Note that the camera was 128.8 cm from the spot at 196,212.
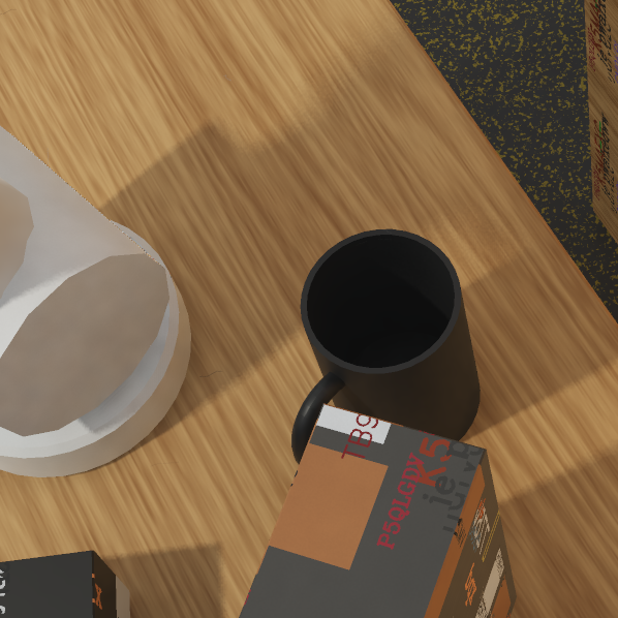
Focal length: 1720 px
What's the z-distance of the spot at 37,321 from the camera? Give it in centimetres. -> The camera is 105.4 cm from the spot at 37,321.
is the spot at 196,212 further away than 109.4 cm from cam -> yes
